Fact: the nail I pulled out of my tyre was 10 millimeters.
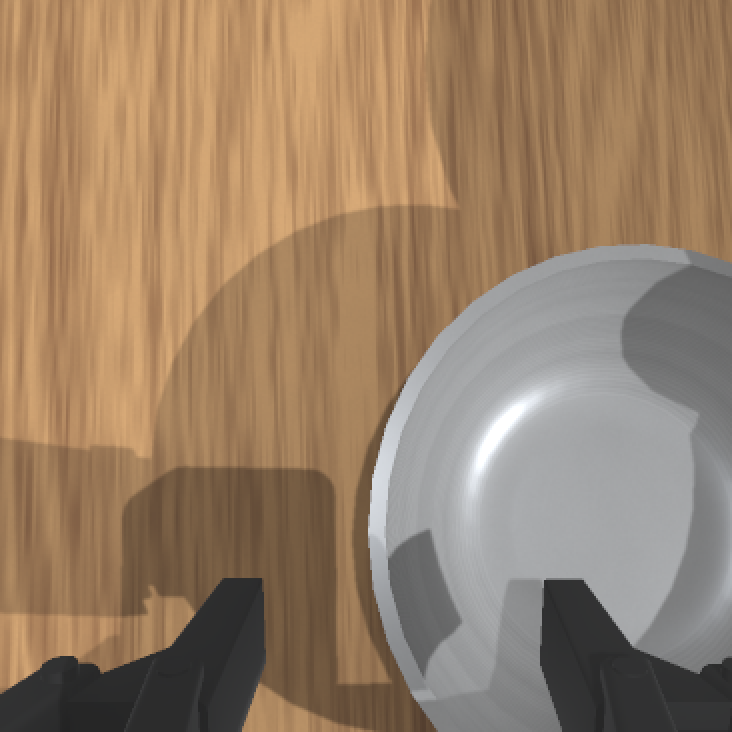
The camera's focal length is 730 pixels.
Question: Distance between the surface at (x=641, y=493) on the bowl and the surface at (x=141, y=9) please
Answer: ~157 millimeters

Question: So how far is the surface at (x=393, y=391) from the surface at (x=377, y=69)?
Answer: ~77 millimeters

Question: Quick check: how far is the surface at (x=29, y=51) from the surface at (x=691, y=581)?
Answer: ~187 millimeters

